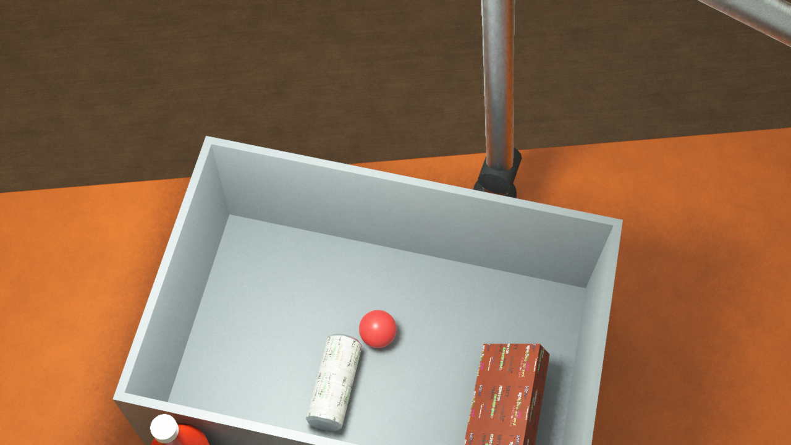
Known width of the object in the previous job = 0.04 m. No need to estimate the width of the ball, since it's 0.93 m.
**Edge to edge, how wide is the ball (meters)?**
0.93 m can't be right. It looks like about 0.06 m.

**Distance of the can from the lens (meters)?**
1.54 m

